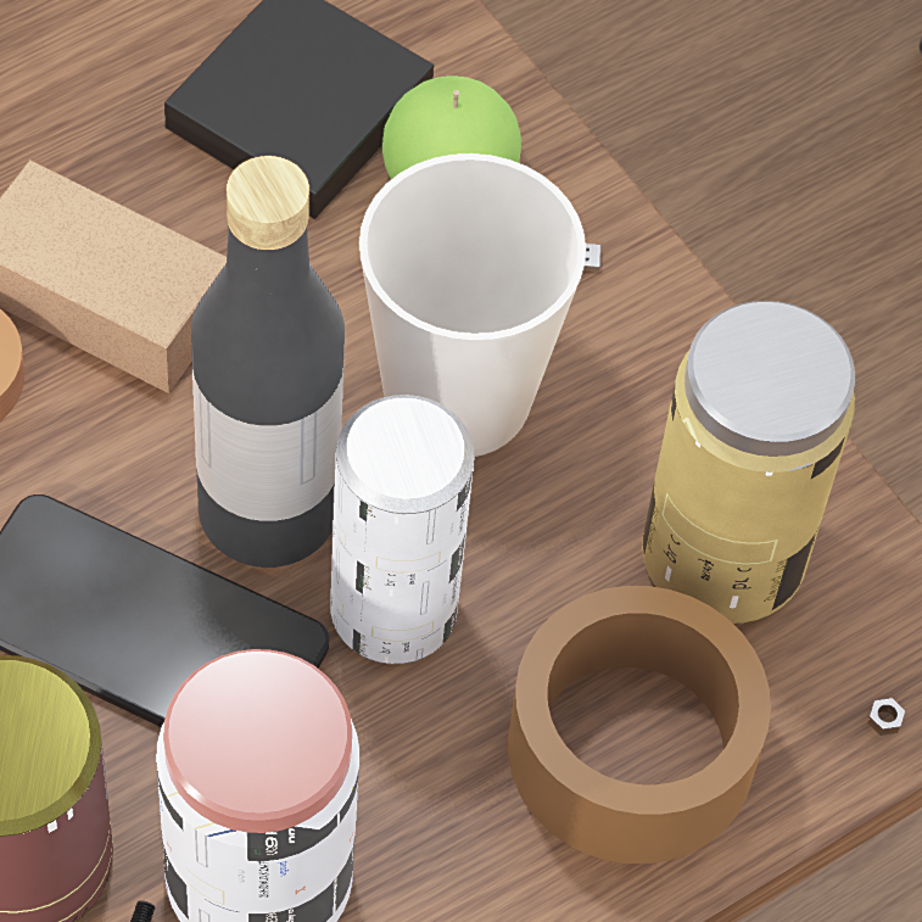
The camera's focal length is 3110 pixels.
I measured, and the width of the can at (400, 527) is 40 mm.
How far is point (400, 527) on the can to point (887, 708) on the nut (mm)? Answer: 183 mm.
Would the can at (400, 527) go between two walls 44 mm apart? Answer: Yes.
